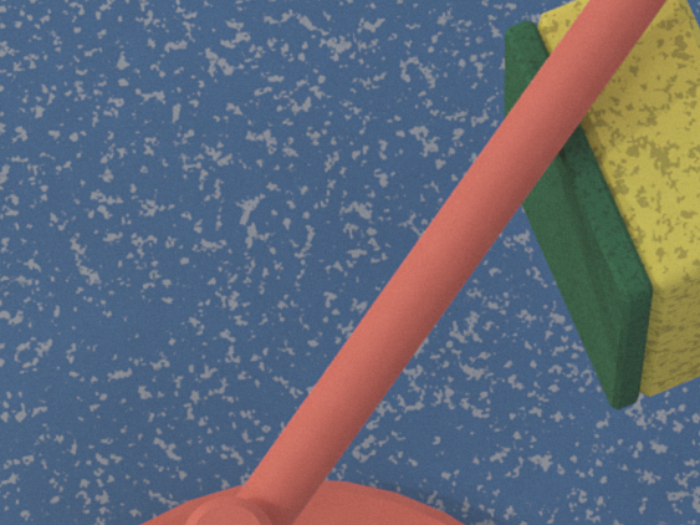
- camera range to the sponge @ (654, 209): 797 mm
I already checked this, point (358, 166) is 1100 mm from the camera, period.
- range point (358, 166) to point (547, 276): 56 mm
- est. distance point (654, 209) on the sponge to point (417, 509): 306 mm
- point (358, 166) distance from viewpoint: 1100 mm
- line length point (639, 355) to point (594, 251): 37 mm
